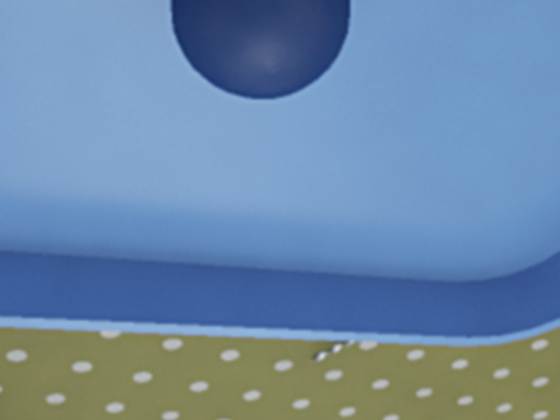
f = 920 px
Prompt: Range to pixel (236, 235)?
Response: around 0.319 metres

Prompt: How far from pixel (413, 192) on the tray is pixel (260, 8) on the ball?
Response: around 0.132 metres

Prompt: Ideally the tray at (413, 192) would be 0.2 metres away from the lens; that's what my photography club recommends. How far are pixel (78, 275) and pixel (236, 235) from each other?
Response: around 0.054 metres

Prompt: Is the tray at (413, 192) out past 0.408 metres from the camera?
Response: no

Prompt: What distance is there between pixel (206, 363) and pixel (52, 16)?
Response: around 0.188 metres

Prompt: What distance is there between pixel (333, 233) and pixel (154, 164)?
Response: around 0.074 metres

